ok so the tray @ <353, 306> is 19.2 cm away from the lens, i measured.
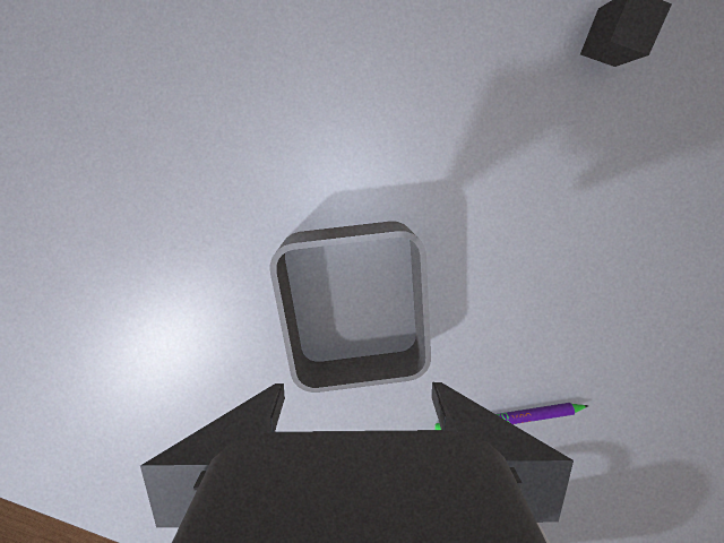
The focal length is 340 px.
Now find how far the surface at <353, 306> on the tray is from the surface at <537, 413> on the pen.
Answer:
14 cm
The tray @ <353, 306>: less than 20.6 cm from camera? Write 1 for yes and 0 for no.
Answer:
1
